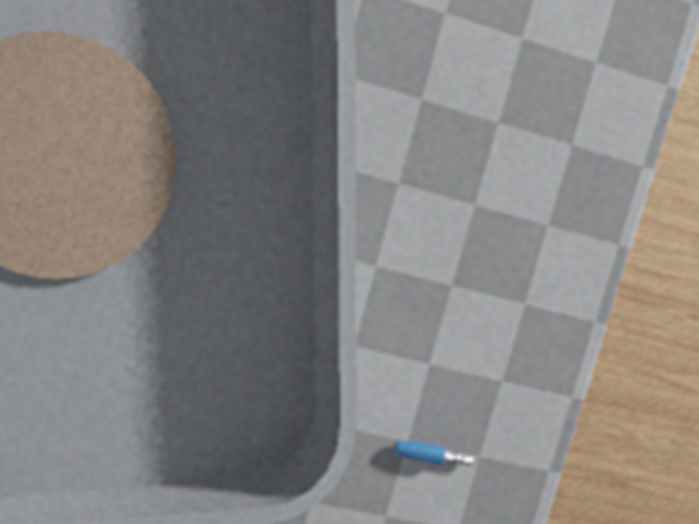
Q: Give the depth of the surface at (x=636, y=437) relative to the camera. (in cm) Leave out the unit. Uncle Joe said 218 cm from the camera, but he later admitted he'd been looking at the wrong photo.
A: 139
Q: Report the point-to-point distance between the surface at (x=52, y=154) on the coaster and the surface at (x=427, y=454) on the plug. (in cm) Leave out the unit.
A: 19
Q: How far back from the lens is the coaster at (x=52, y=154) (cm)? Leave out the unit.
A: 38
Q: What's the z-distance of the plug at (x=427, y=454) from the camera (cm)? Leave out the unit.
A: 43
